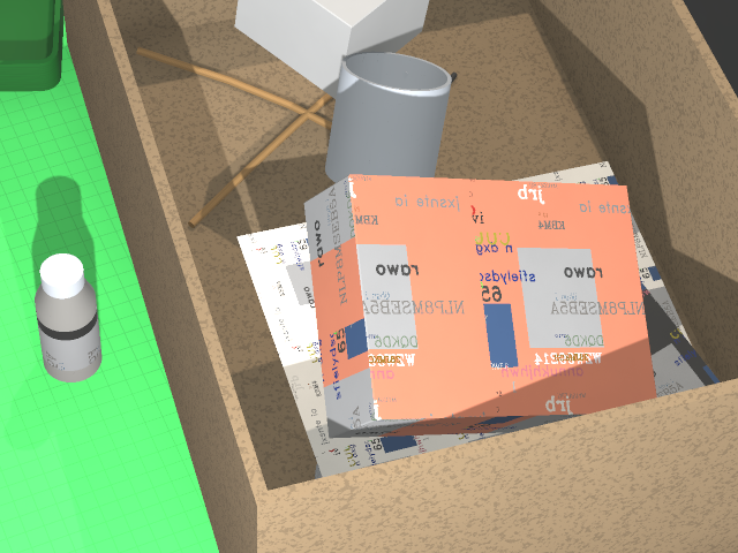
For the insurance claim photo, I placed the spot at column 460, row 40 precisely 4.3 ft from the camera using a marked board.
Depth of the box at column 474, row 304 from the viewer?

3.2 ft.

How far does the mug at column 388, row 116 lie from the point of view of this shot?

3.6 ft.

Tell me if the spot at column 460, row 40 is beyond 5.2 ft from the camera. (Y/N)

N.

